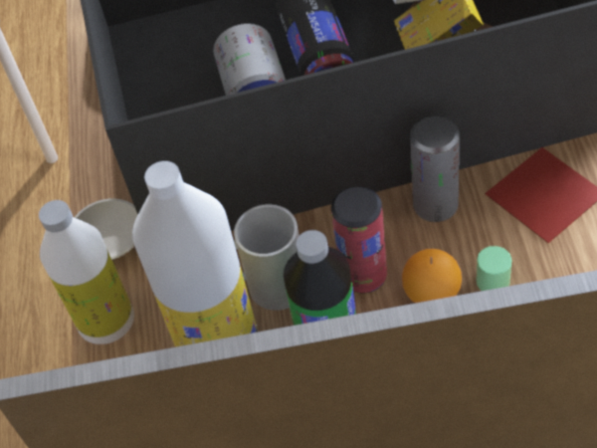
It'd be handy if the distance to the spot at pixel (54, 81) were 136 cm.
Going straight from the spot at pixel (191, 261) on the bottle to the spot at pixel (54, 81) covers 194 cm.
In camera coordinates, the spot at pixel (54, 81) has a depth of 280 cm.
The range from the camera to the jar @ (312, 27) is 133 cm.
